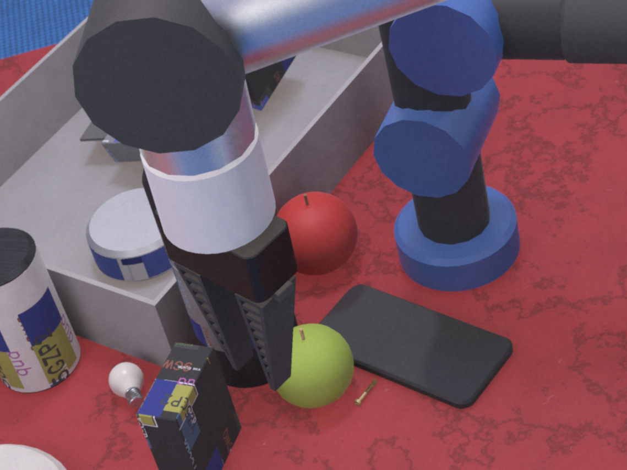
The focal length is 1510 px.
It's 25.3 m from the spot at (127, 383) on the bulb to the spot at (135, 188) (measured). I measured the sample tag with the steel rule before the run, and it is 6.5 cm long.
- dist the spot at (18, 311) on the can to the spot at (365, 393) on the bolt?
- 26.3 cm.
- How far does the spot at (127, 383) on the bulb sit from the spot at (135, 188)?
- About 25.3 cm, going by the photo. Is 25.3 m a typo?
